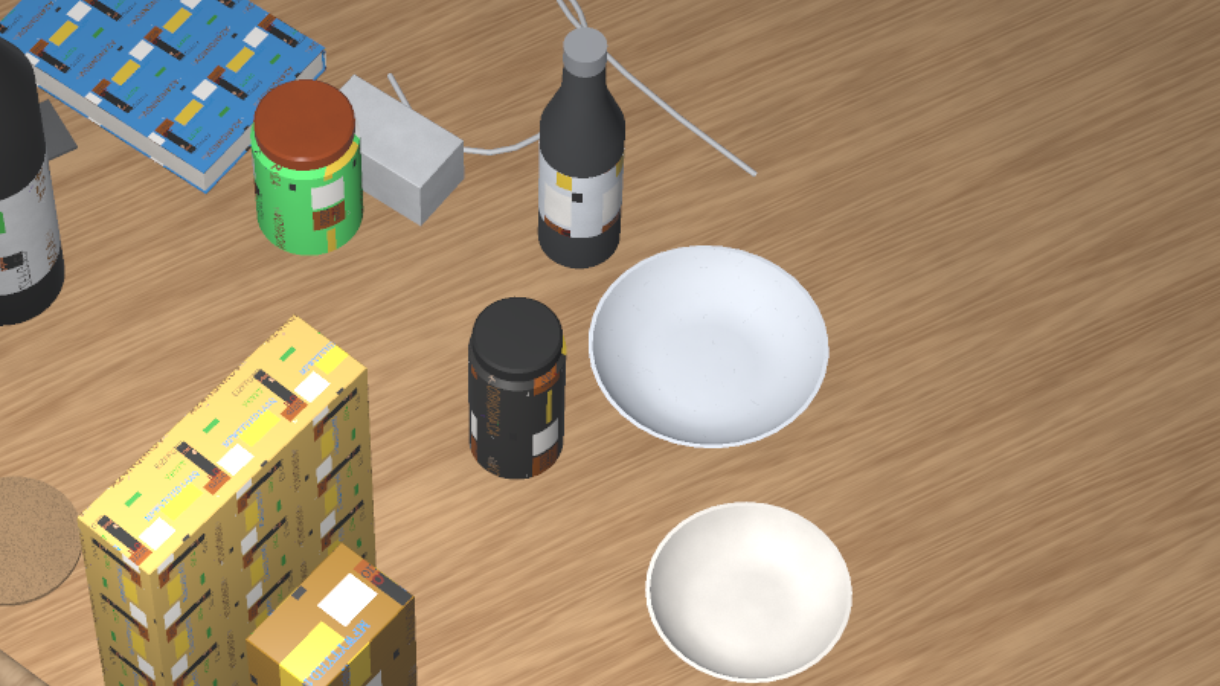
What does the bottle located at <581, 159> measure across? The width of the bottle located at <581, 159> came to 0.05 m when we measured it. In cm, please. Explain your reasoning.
True size ≈ 5.0 cm (given)
Answer: 5.0 cm
